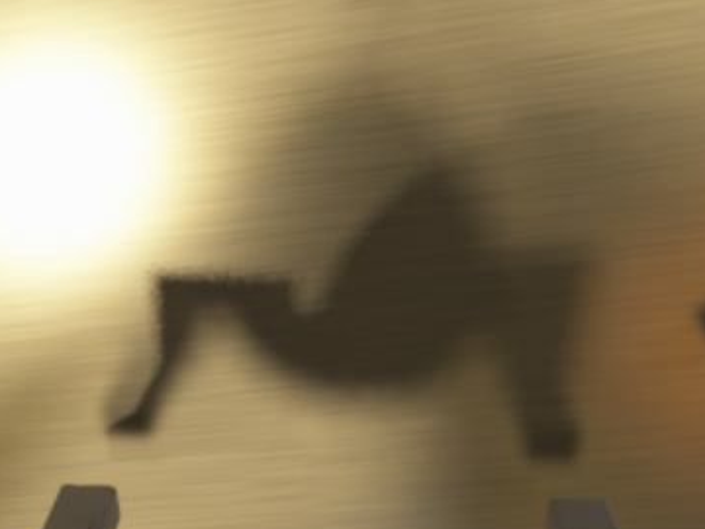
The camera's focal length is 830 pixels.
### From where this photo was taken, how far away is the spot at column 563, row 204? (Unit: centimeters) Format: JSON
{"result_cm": 12.3}

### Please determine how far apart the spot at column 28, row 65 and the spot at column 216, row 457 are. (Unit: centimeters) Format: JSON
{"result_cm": 7}

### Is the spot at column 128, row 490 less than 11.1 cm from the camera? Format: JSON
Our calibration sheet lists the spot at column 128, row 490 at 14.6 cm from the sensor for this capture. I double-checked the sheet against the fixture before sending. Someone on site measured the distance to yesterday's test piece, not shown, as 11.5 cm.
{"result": false}

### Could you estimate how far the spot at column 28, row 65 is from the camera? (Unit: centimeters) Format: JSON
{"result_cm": 11.5}

